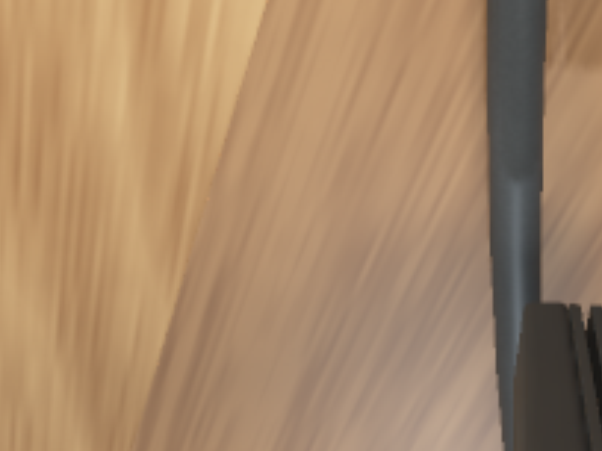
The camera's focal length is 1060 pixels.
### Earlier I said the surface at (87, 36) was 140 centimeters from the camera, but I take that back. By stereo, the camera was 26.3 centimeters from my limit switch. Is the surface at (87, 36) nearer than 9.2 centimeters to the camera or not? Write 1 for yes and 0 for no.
0

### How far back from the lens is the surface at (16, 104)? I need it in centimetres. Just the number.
12.2

